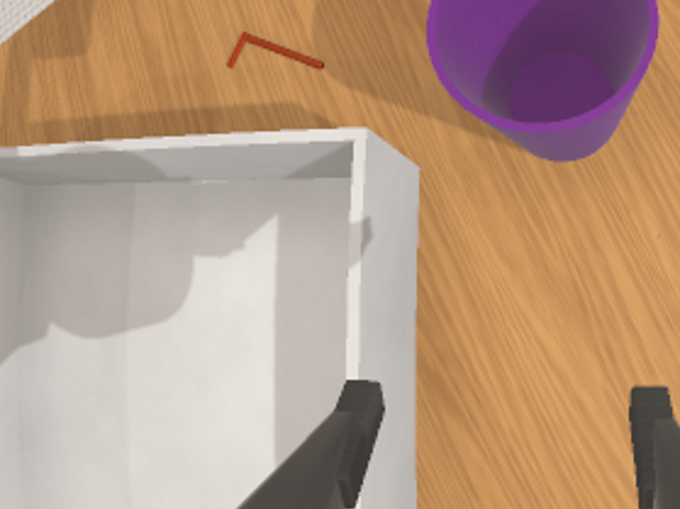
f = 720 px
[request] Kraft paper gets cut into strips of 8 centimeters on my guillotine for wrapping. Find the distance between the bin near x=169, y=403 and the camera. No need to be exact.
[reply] 35 centimeters
